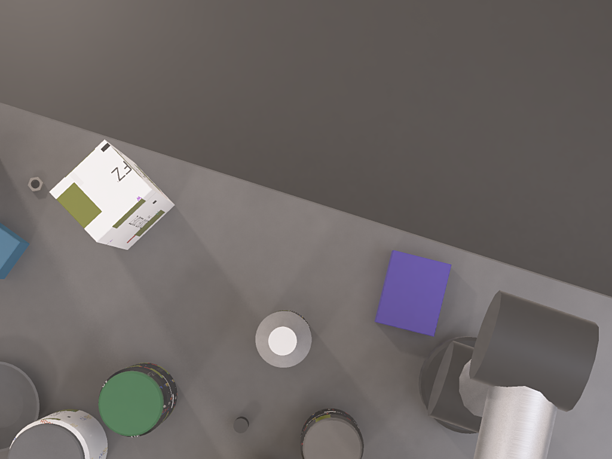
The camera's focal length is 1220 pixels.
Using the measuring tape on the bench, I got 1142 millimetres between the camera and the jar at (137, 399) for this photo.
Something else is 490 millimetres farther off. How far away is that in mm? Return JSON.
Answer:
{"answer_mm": 1632}
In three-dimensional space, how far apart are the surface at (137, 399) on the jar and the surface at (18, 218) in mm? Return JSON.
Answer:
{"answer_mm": 252}
